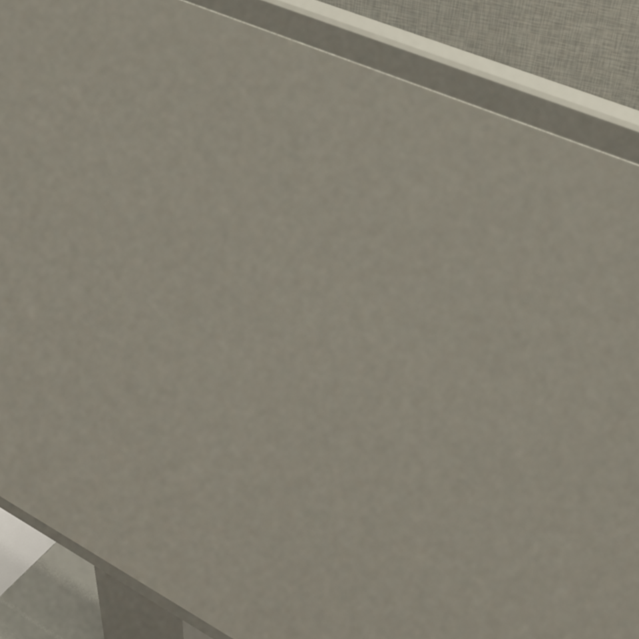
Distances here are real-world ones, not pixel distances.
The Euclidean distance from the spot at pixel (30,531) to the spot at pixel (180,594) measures 230 mm.
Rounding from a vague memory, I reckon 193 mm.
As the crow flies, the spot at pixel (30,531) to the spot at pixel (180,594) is 230 mm.
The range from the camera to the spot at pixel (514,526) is 359 mm.
